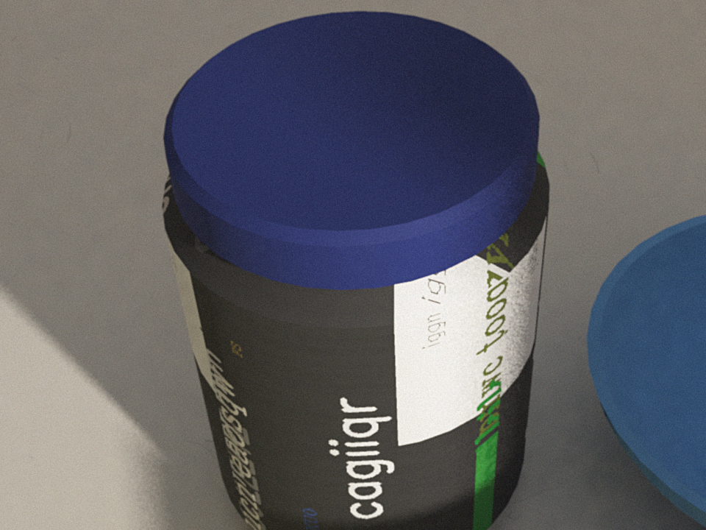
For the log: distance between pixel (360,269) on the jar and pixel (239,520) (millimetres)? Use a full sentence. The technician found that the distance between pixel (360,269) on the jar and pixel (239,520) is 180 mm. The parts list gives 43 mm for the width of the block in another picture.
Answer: The segment joining pixel (360,269) on the jar and pixel (239,520) has a length of 180 mm.
